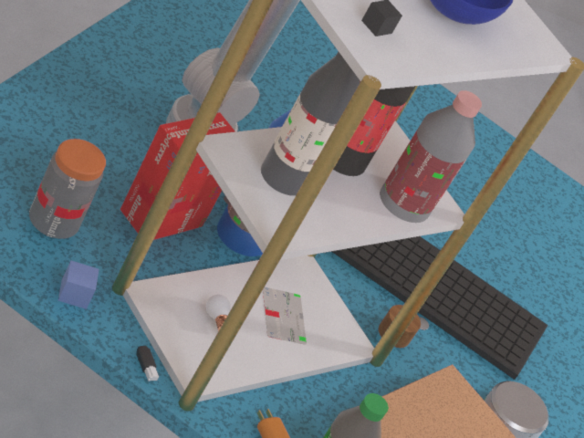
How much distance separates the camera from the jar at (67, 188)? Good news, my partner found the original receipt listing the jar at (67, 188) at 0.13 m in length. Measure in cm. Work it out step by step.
Real size ≈ 13.0 cm (your figure)
Edges: (47, 235), (88, 141)
Apparent size = √((88 − 47)² + (235 − 141)²) = 103 px
Focal length ≈ 1620 px
Distance from the camera = focal length × real size / apparent size = 1620 × 13.0 / 103 = 204.5 cm
